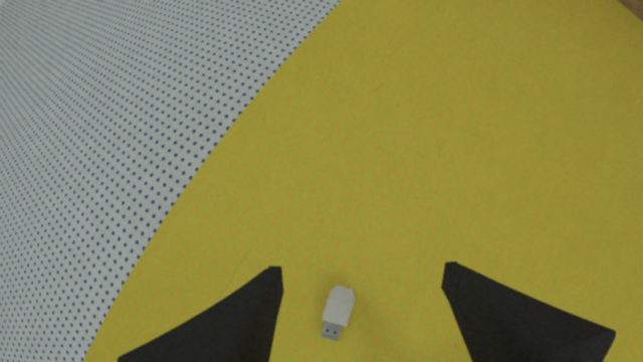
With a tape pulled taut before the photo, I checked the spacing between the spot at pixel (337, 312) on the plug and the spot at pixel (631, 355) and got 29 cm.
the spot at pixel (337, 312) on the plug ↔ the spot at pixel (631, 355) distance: 29 cm.
